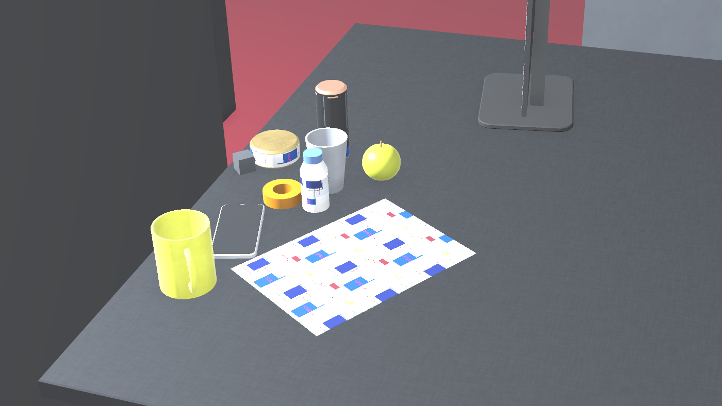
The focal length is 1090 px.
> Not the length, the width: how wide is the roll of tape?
0.2 ft.
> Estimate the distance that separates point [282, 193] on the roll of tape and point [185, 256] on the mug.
1 ft.
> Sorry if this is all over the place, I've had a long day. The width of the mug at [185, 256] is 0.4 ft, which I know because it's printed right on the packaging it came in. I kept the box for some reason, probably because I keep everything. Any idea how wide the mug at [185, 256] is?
0.4 ft.
